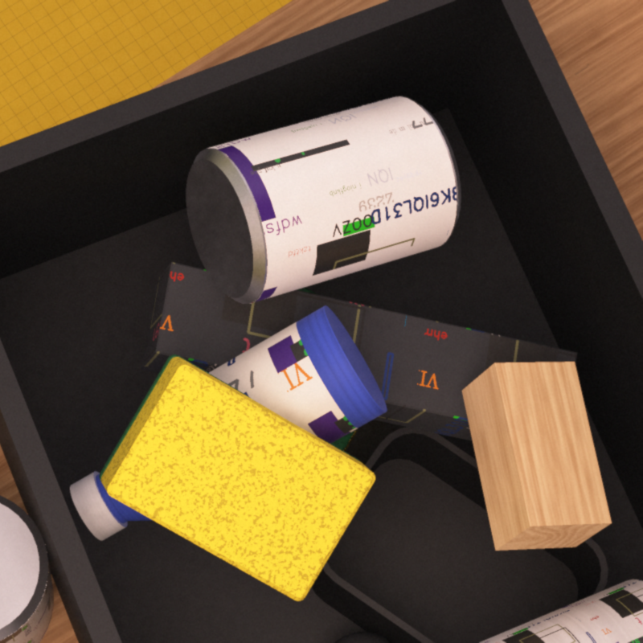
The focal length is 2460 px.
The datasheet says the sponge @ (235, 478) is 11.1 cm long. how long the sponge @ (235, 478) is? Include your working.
Actual size ≈ 11.1 cm, as given
There's nothing to calculate: the length is 11.1 cm.
